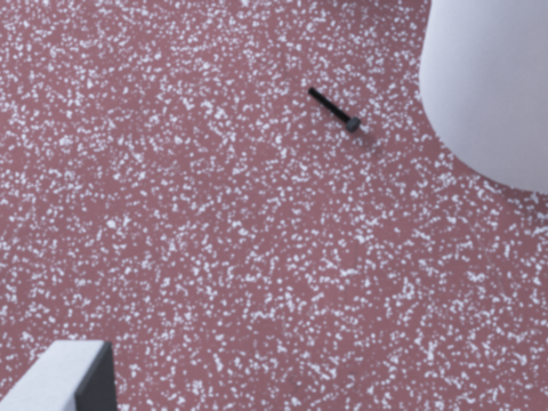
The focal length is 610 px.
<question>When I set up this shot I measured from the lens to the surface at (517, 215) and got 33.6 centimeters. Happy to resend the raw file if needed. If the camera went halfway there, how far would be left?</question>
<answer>16.8 centimeters</answer>
